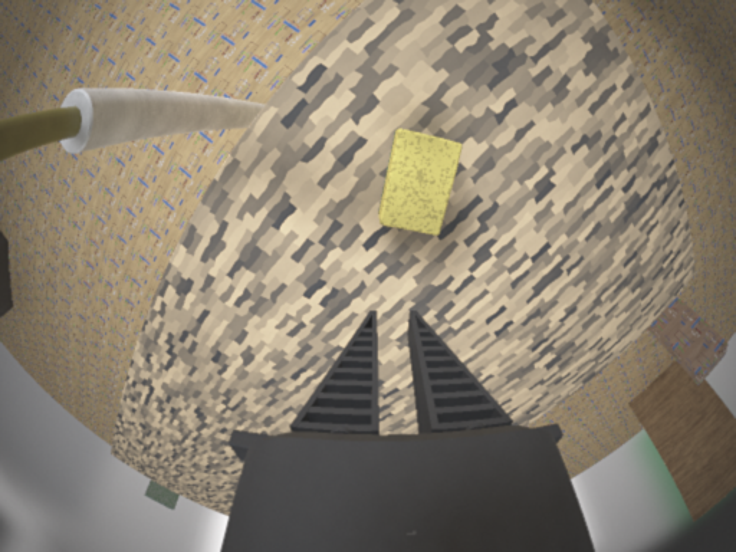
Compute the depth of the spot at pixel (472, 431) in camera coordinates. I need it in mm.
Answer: 63
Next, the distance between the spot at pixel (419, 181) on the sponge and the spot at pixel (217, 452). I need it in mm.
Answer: 714
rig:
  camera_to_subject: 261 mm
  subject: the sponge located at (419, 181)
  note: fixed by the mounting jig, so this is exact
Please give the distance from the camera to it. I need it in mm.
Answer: 261
